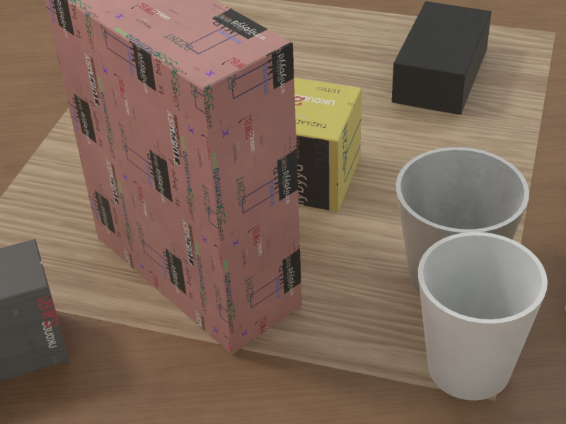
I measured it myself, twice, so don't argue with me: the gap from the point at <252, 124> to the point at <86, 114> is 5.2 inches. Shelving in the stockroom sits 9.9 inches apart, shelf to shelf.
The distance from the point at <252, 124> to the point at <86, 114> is 5.2 inches.
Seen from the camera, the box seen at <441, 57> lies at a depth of 29.9 inches.
